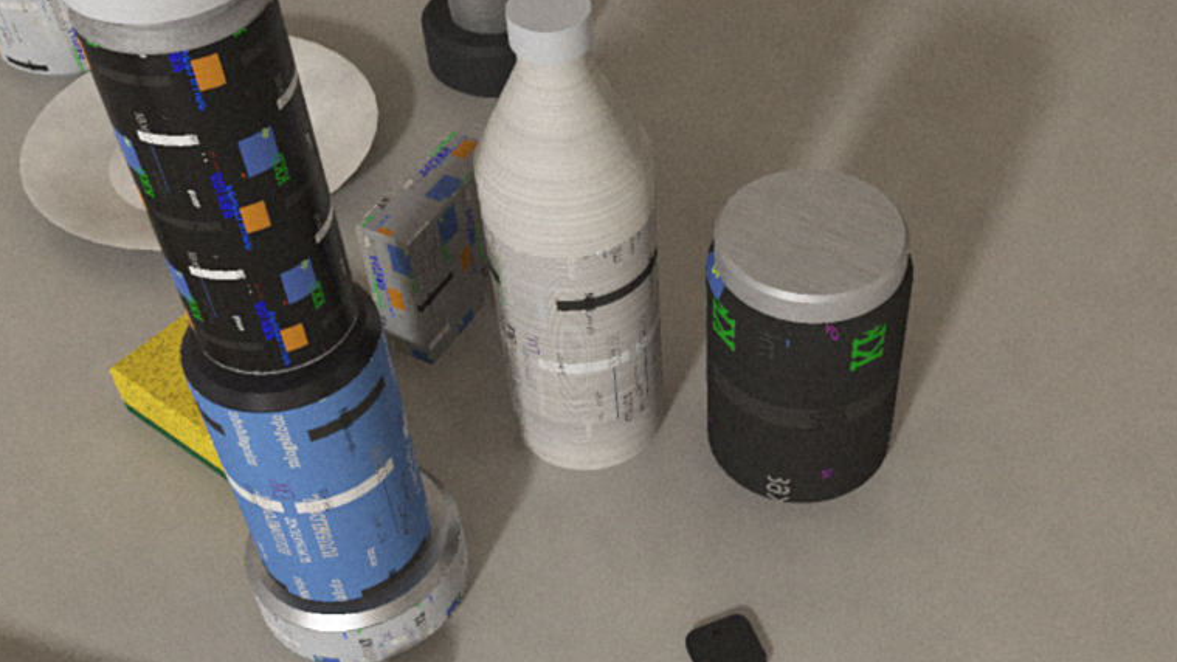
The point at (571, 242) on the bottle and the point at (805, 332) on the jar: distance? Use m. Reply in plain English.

Just about 0.095 m.

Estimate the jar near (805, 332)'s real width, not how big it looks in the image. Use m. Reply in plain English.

Something like 0.079 m.

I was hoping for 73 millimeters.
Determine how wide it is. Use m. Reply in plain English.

Looks like 0.079 m.

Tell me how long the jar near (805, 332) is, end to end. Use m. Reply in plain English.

0.144 m.

